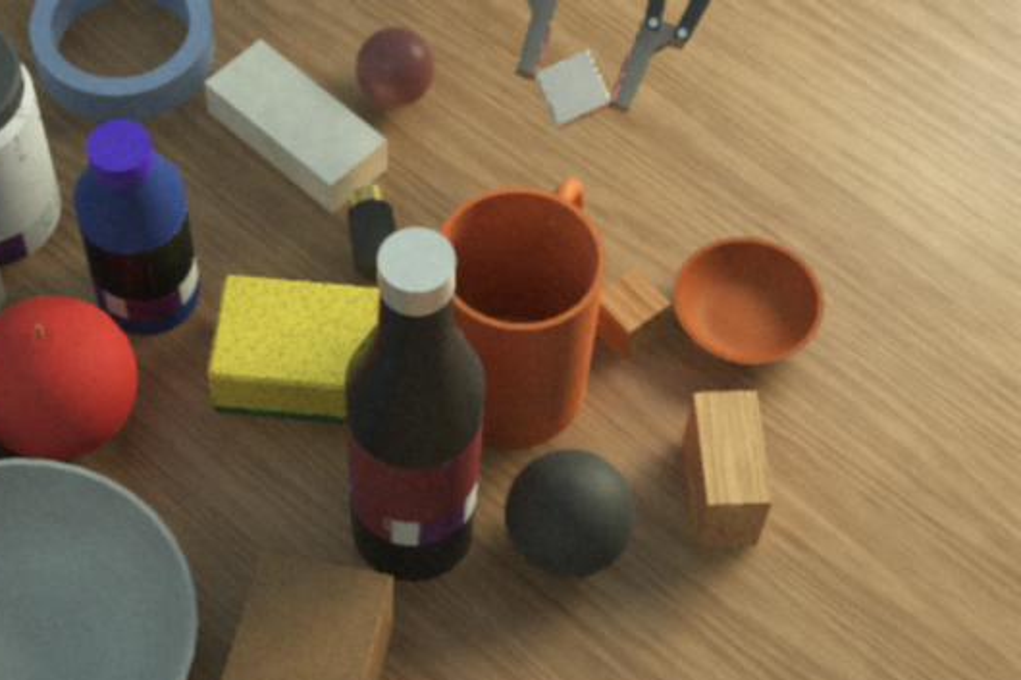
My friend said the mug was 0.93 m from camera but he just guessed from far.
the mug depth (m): 1.01
